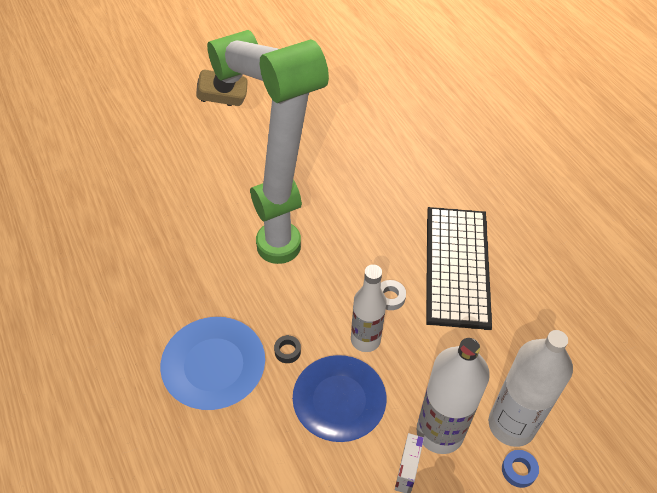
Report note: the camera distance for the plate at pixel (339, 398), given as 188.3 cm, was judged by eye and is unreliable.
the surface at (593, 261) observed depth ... 155.5 cm.
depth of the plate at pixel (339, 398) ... 134.9 cm.
